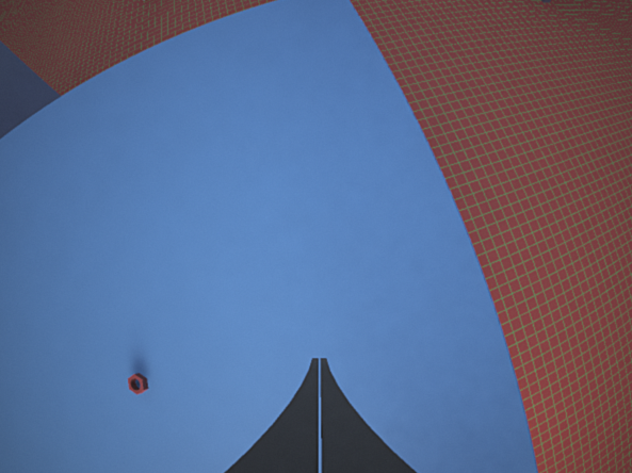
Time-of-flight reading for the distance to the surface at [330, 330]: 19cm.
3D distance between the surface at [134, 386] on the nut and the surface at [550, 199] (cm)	97
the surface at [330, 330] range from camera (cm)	19
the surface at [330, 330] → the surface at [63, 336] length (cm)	20
